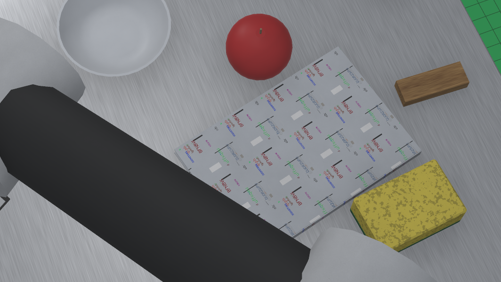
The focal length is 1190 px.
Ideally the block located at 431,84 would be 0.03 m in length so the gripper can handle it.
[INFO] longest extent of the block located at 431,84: 0.09 m
